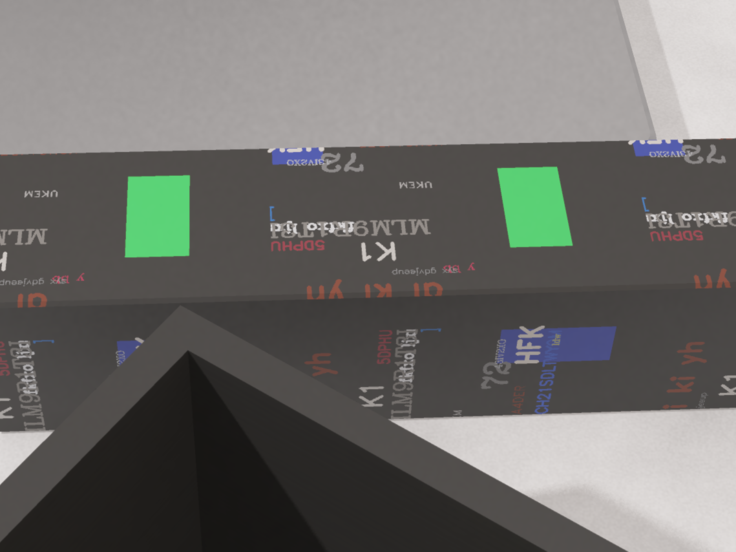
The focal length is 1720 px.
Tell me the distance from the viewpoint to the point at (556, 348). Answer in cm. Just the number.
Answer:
36.9
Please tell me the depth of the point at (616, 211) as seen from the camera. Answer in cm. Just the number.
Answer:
37
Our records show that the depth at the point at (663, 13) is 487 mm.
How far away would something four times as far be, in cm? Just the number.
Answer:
194.8
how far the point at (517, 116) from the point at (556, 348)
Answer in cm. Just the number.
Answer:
8.7
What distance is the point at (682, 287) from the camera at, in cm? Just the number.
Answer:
36
